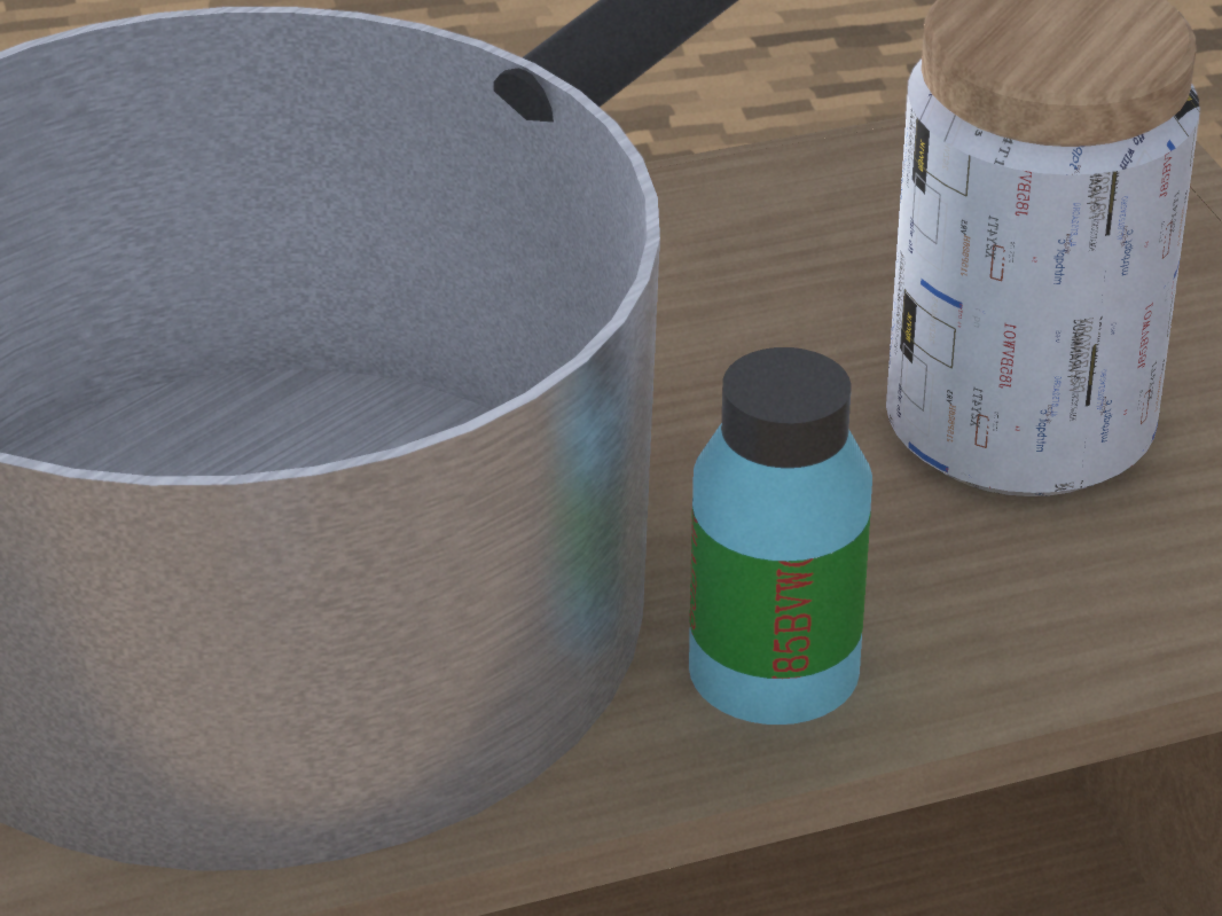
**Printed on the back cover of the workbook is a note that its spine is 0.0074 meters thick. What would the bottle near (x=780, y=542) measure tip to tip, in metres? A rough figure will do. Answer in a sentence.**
The true length of the bottle near (x=780, y=542), not its pixel size, is 0.09 meters.

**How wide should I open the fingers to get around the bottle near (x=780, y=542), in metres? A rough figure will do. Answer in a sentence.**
Edge to edge, the bottle near (x=780, y=542) spans 0.04 meters.

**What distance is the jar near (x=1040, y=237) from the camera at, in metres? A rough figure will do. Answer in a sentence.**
The range from the camera to the jar near (x=1040, y=237) is 0.78 meters.

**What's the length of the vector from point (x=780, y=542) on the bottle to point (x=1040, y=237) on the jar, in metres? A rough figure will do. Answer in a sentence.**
Point (x=780, y=542) on the bottle and point (x=1040, y=237) on the jar are 0.11 meters apart.

